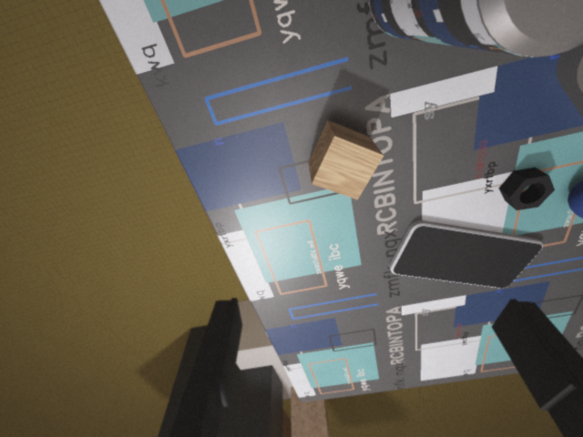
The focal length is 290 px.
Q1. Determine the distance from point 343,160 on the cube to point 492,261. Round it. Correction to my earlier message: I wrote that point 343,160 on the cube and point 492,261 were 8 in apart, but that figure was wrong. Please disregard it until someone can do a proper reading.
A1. 9 in

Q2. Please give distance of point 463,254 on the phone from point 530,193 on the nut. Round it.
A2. 3 in

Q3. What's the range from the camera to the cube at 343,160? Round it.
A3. 8 in

